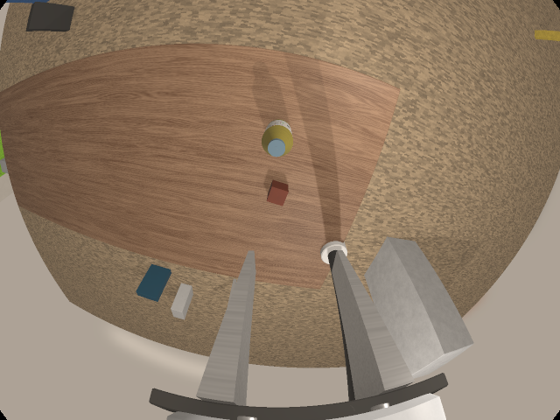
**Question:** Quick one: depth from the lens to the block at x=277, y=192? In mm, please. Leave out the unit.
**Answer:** 537

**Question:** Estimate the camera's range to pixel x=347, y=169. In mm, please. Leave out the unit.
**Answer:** 546

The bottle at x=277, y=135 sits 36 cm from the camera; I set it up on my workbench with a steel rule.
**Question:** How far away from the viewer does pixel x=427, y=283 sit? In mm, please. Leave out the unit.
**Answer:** 1308

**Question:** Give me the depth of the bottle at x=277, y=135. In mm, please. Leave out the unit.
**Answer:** 360

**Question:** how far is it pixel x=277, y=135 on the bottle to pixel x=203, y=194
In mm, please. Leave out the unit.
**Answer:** 318

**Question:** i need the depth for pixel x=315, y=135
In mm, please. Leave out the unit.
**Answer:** 492

